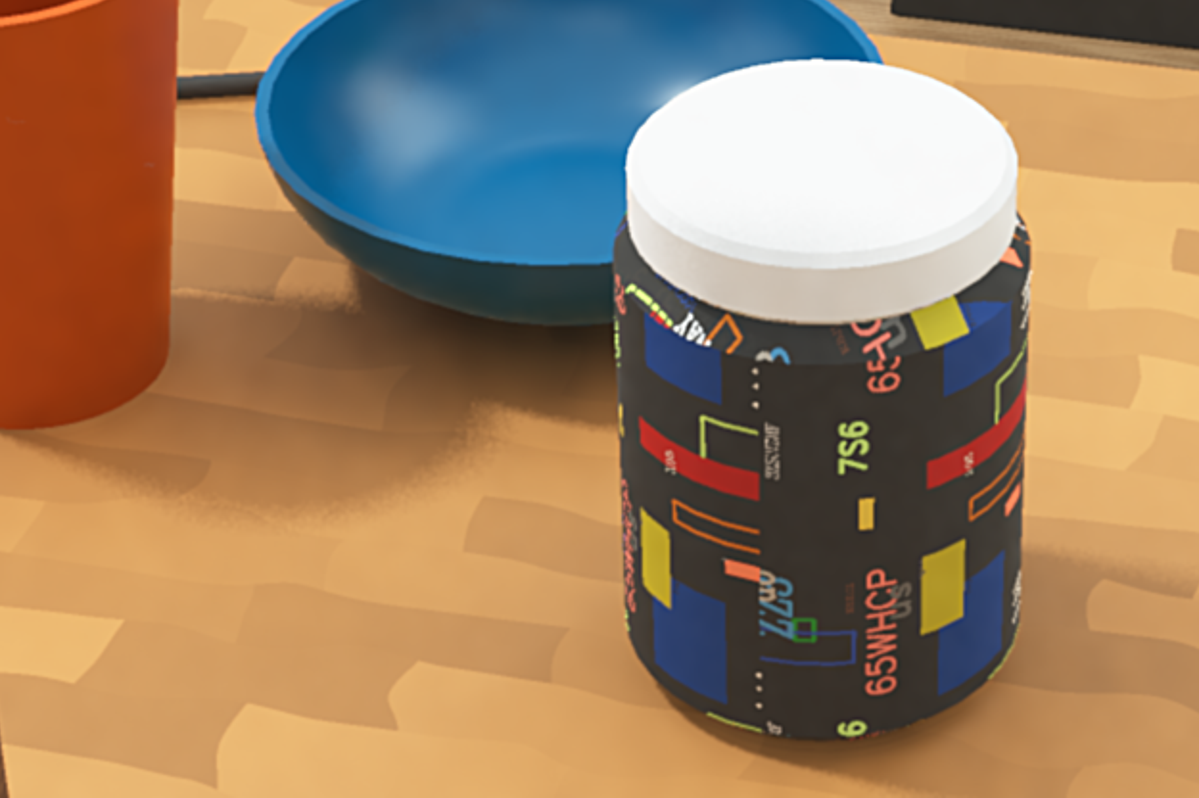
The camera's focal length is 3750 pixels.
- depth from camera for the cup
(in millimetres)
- 743 millimeters
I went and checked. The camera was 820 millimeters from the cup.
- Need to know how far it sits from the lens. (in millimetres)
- 820 millimeters
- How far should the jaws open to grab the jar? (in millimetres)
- 82 millimeters
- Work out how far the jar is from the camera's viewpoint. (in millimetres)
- 725 millimeters
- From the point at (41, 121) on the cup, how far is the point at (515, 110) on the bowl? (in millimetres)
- 182 millimeters
